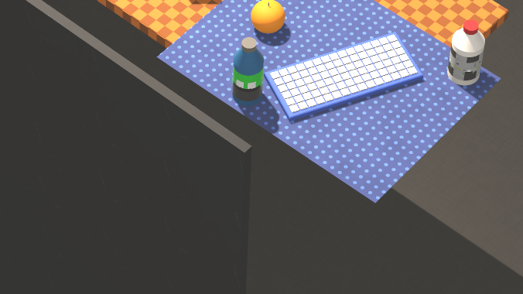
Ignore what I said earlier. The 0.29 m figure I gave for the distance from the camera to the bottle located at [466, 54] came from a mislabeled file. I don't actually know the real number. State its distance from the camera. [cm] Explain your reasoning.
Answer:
Real size ≈ 6.5 cm
Opposite edges: (450, 49), (482, 55)
Apparent size = sqrt((482 - 450)^2 + (55 - 49)^2) = 33 px
Focal length ≈ 2040 px
Distance from the camera = focal length * real size / apparent size = 2040 * 6.5 / 33 = 401.8 cm
